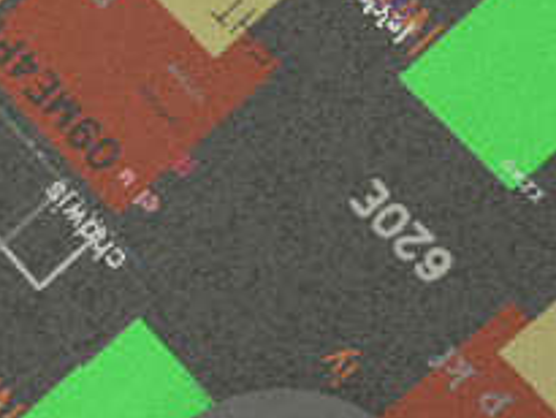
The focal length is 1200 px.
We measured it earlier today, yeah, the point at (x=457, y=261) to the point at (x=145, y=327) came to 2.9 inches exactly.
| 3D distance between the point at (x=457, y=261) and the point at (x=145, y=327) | 2.9 inches |
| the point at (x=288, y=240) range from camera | 11.3 inches |
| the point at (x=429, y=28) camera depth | 11.6 inches |
